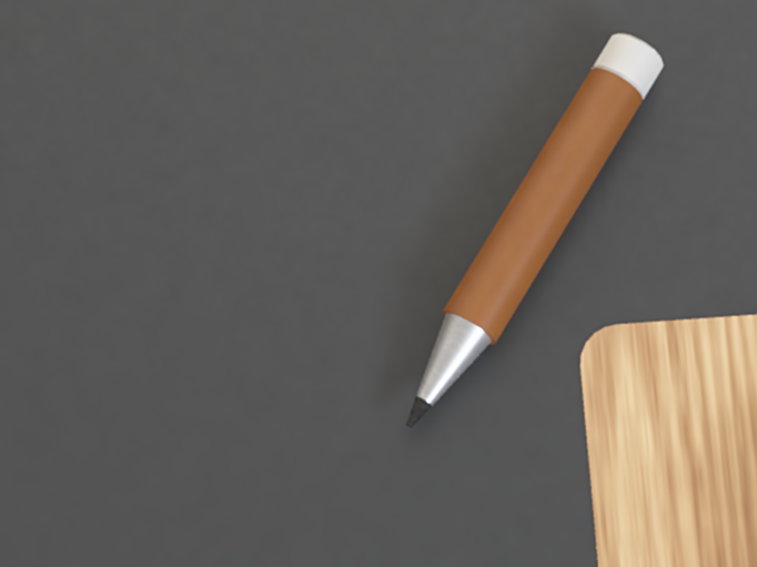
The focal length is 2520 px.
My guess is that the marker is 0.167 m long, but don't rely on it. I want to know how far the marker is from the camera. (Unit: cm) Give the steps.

Actual size: about 13.0 cm
Edge pixels: (408, 426), (643, 41)
Size in pixels = sqrt((643 - 408)^2 + (426 - 41)^2) = 451 px
Distance from the camera = focal length * actual size / size in pixels = 2520 * 13.0 / 451 = 72.6 cm
